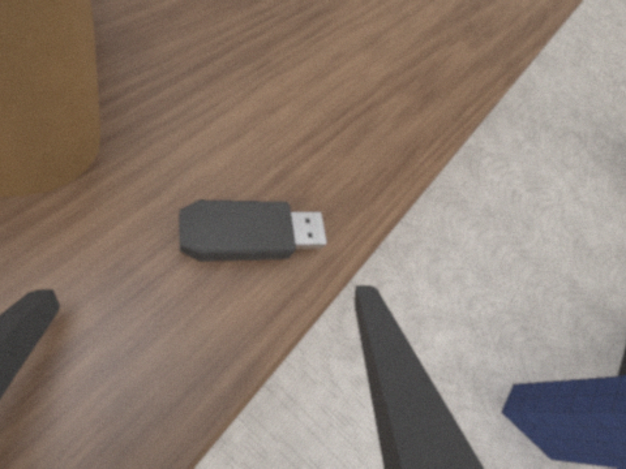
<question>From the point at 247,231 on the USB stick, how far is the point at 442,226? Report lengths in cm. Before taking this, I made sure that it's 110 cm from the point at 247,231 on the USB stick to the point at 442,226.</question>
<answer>It comes to 110 cm.</answer>
